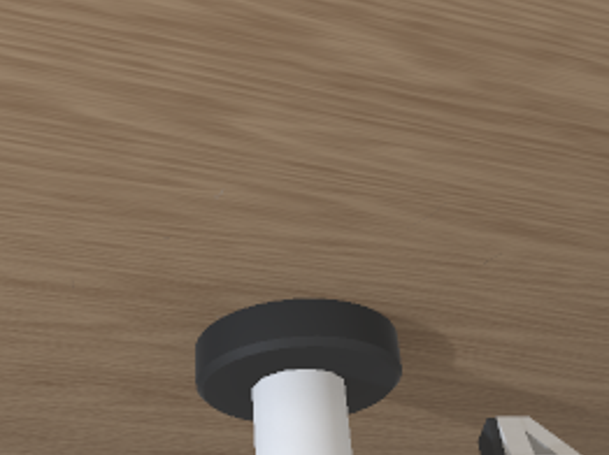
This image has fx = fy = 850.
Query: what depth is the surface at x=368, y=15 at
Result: 22.3 cm
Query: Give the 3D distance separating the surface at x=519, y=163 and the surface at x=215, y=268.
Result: 11.3 cm
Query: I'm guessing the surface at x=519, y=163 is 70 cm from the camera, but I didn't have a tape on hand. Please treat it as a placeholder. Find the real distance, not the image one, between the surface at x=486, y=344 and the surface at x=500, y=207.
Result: 11 cm
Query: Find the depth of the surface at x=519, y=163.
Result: 28 cm
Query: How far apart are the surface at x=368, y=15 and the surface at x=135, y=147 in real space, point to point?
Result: 8 cm
